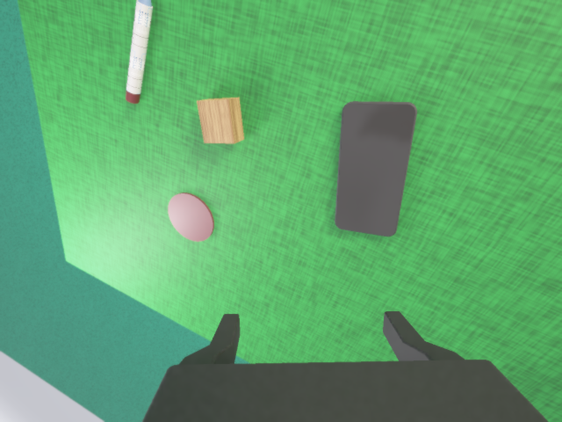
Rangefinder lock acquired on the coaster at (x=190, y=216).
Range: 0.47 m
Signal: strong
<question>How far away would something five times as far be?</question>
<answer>2.35 m</answer>
